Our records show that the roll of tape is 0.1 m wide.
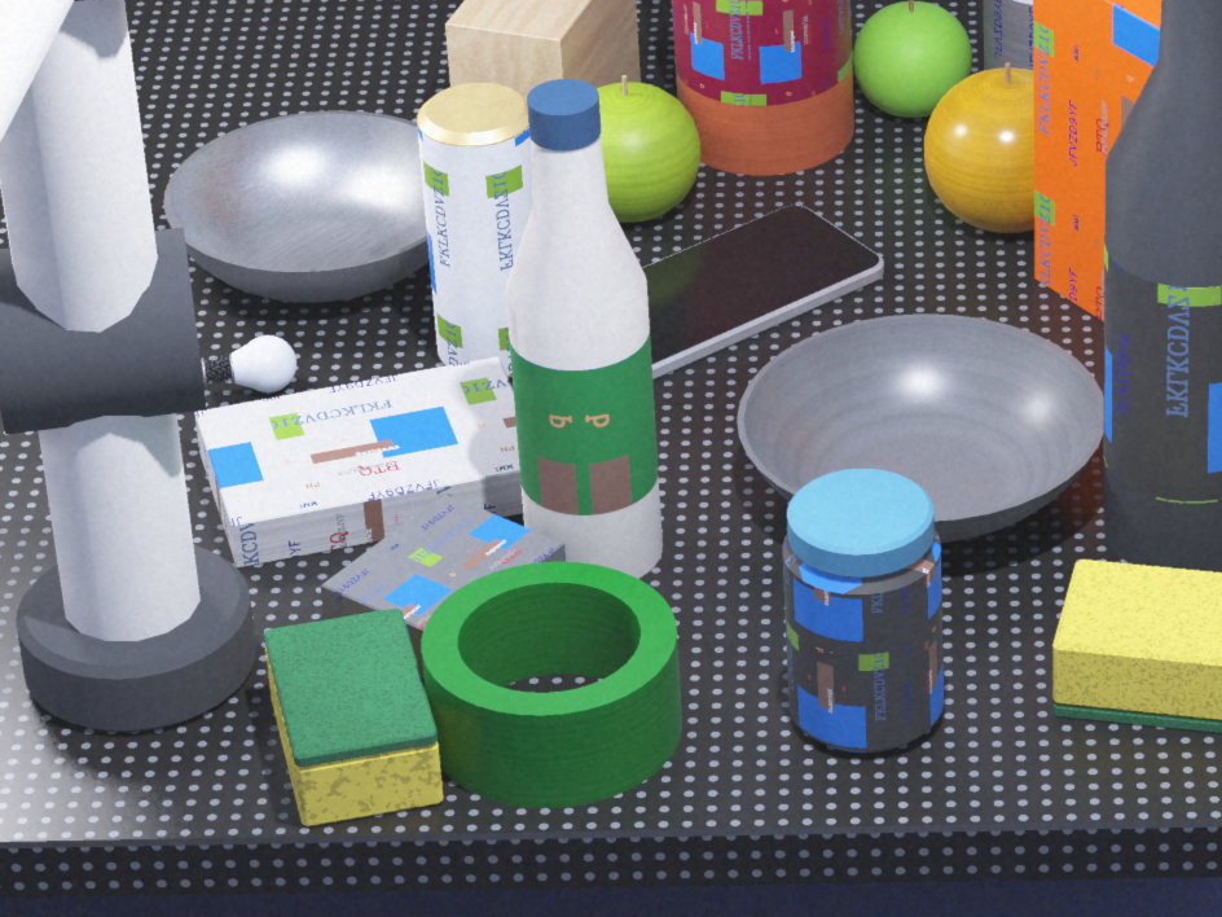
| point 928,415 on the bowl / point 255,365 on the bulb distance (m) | 0.3 |
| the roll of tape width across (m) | 0.1 |
